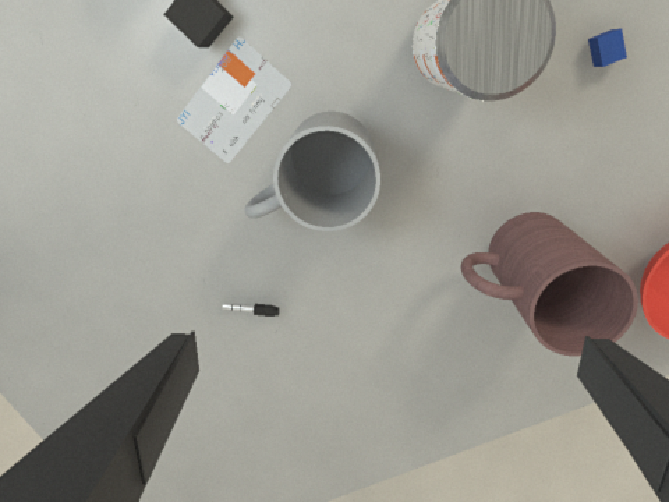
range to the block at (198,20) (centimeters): 35
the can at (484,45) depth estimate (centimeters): 27
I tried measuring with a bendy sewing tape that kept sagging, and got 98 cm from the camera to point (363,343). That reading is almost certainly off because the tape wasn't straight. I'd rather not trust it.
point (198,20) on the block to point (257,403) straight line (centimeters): 36
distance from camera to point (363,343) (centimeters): 48
